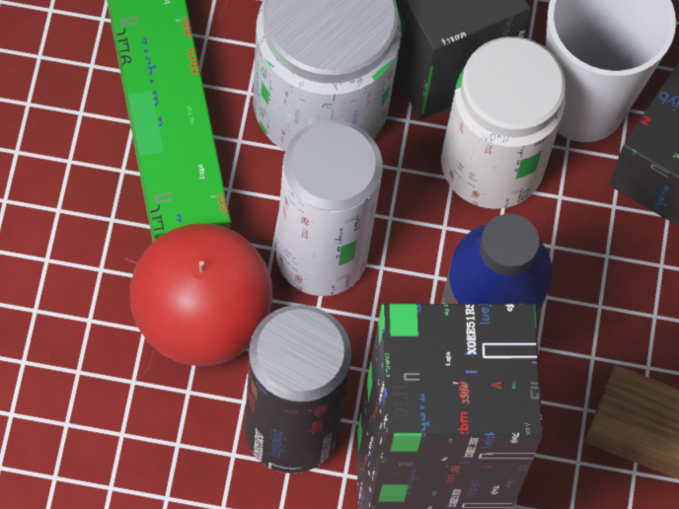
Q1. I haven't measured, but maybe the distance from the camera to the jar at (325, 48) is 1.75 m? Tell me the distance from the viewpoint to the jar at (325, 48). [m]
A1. roughly 1.41 m

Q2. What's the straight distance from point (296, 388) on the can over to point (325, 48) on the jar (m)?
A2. roughly 0.2 m

